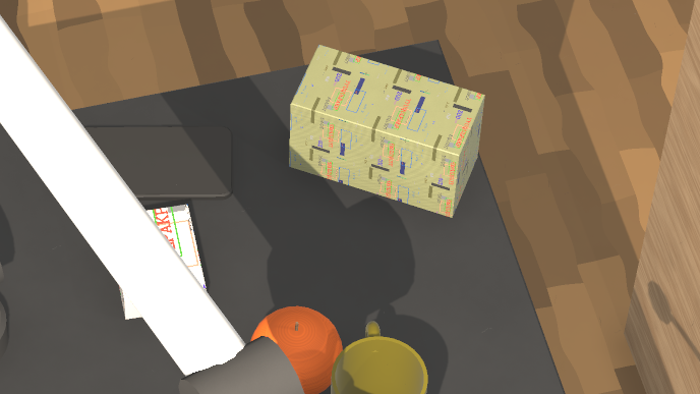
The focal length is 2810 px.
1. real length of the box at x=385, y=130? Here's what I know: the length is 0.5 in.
It looks closer to 0.5 feet, so I'd double-check that 0.5 in.
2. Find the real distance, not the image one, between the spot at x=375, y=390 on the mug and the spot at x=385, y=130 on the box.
0.7 feet
